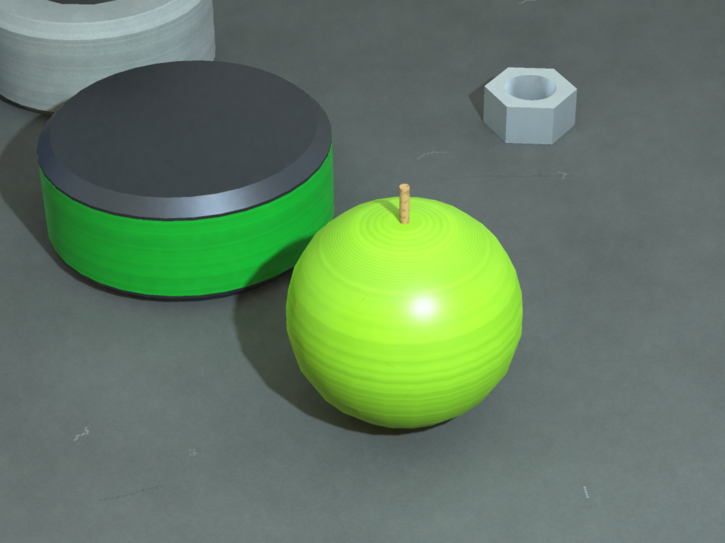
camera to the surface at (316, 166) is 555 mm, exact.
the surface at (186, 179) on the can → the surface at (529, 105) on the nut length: 140 mm
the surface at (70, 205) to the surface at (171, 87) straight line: 64 mm
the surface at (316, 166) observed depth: 555 mm
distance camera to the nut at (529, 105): 623 mm
